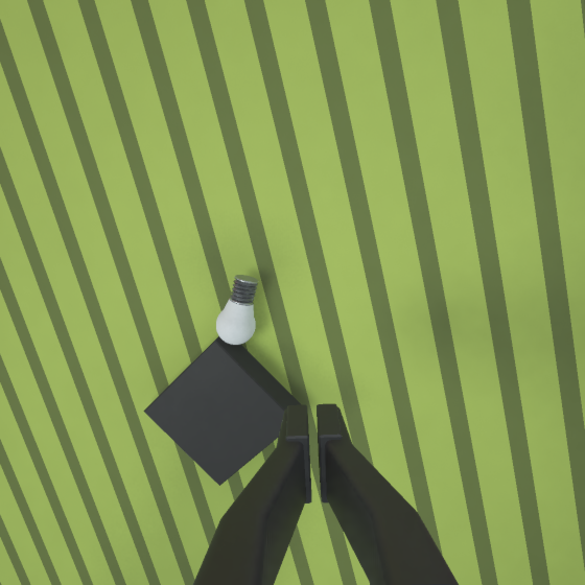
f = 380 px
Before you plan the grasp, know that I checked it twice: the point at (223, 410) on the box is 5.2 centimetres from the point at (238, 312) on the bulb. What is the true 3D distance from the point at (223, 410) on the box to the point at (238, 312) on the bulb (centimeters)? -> It's 5.2 centimetres, as stated.
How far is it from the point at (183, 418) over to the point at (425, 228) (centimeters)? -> 15.3 centimetres
